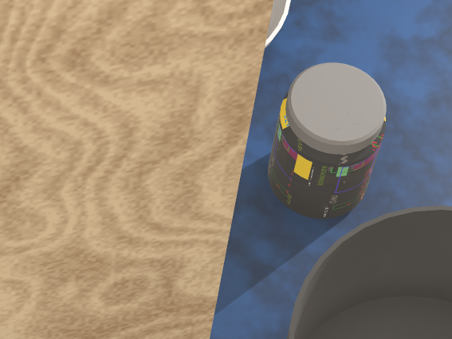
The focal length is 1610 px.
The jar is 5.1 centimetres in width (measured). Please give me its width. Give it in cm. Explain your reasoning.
Actual size: about 5.1 cm (given)
There's nothing to calculate: the width is 5.1 cm.
